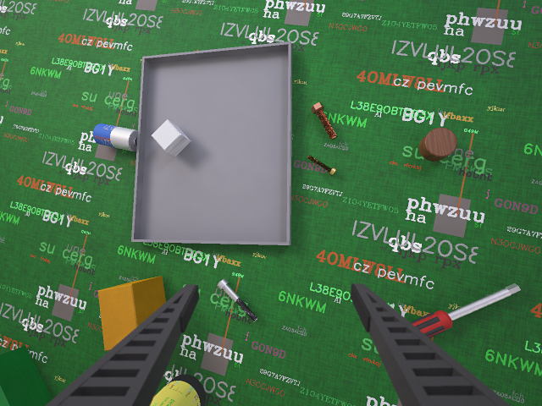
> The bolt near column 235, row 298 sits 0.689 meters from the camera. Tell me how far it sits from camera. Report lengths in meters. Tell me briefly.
According to the information above, 0.689 meters.
